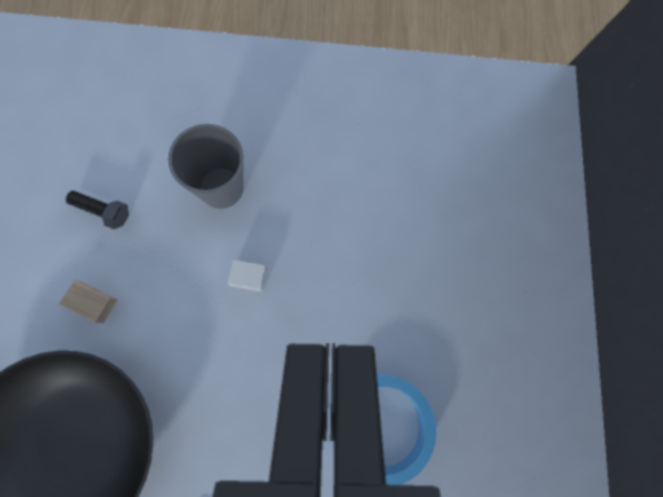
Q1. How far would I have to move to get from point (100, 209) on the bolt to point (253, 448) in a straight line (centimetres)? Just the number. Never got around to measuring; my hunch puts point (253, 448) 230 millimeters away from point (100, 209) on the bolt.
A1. 27.6

